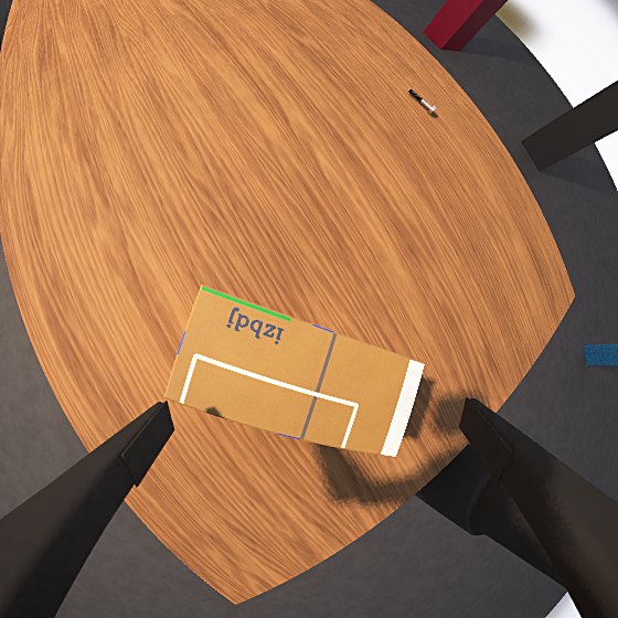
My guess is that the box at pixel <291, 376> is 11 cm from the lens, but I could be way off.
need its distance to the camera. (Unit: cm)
approximately 12 cm

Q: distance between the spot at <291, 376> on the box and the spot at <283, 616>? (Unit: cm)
approximately 139 cm

